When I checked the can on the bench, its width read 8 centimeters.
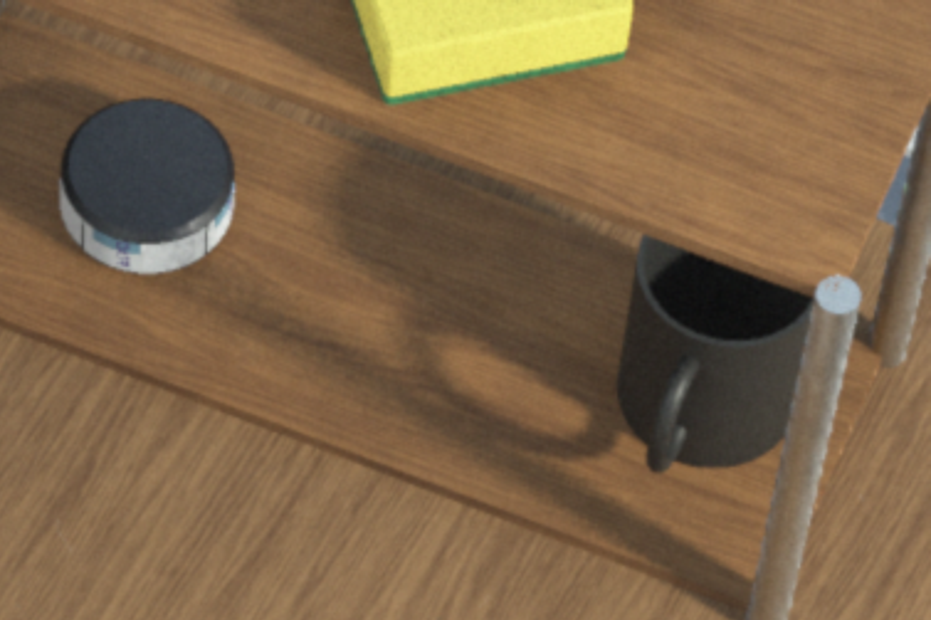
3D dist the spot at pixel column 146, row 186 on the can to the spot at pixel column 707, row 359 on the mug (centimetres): 29
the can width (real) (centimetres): 8
